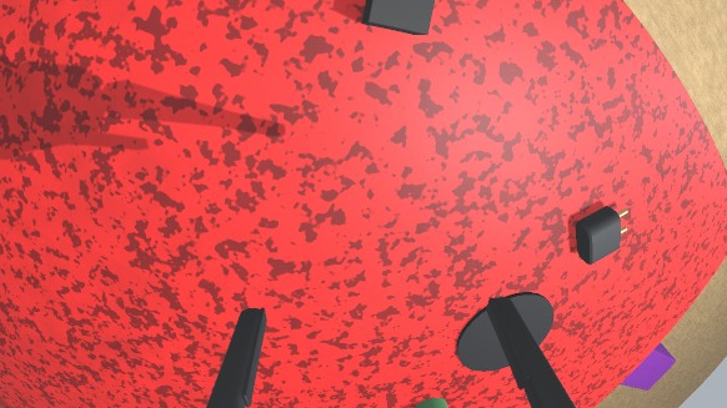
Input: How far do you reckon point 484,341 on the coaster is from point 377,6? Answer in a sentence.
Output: Point 484,341 on the coaster and point 377,6 are 29.2 cm apart.
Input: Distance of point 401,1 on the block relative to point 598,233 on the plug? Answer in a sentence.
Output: A string stretched from point 598,233 on the plug to point 401,1 on the block would measure 22.9 cm.
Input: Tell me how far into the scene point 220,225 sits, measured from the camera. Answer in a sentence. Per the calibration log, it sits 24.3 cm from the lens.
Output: Point 220,225 sits 24.3 cm from the camera.
